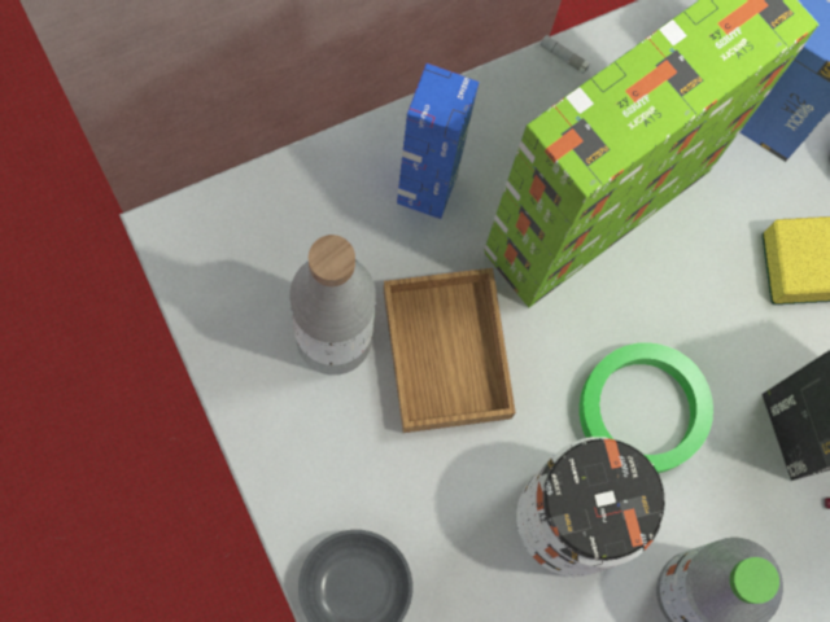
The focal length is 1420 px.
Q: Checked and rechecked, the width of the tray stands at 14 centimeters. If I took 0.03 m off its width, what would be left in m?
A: 0.11
